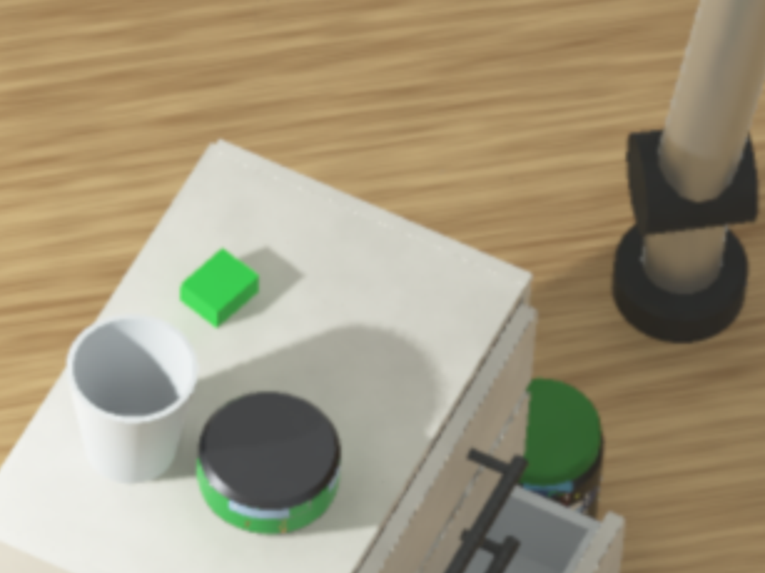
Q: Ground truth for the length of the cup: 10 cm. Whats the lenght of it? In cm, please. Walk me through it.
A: True span ≈ 10.0 cm (from the question)
There's nothing to calculate: the length is 10.0 cm.
